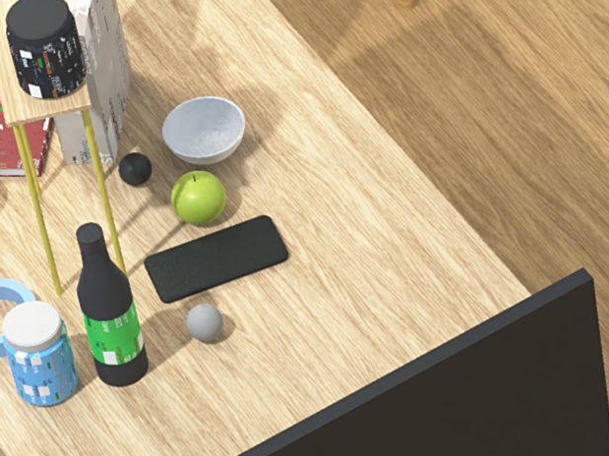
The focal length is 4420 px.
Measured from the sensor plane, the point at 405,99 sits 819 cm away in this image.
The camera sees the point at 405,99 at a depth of 819 cm.
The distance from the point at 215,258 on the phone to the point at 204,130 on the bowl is 28 cm.
